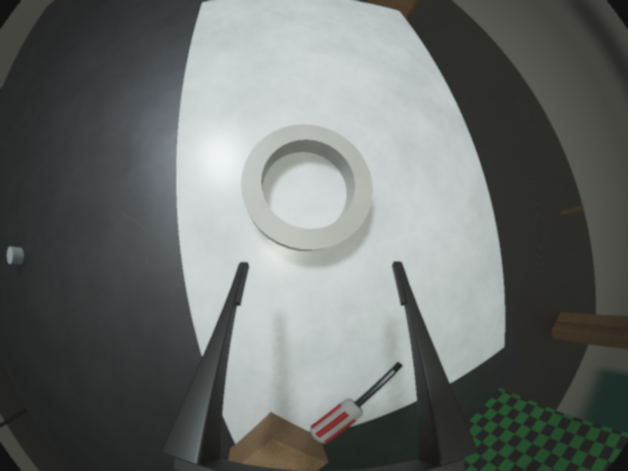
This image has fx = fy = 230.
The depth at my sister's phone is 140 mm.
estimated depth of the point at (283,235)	172 mm
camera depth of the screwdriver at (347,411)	164 mm
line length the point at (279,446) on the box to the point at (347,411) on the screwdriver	68 mm
